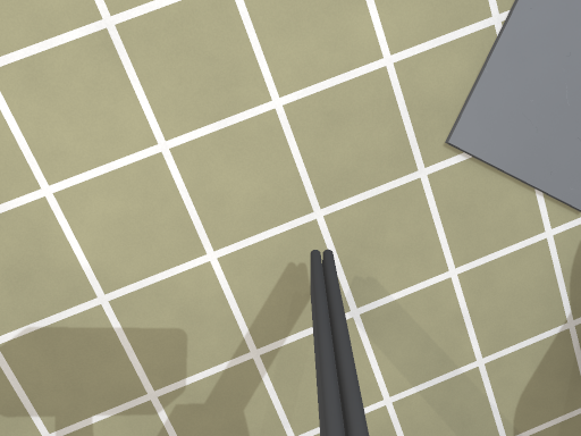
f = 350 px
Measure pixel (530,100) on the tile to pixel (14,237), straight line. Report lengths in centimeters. About 23.9 cm.
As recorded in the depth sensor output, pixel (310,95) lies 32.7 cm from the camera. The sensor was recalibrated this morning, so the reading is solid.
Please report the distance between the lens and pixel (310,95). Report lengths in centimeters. 32.7 cm.
